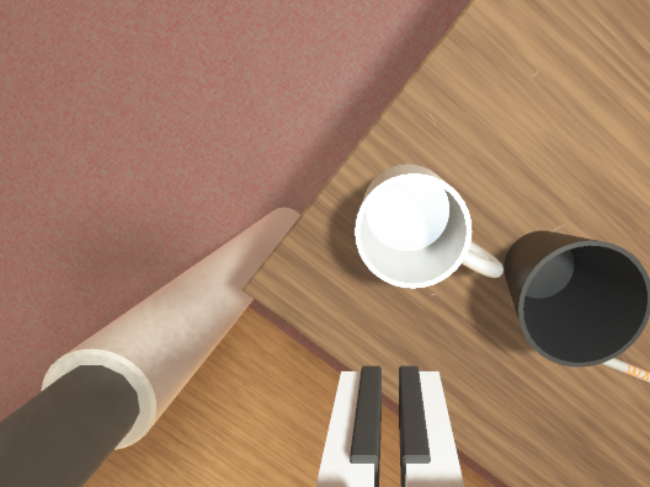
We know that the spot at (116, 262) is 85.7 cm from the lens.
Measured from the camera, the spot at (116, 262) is 85.7 cm away.
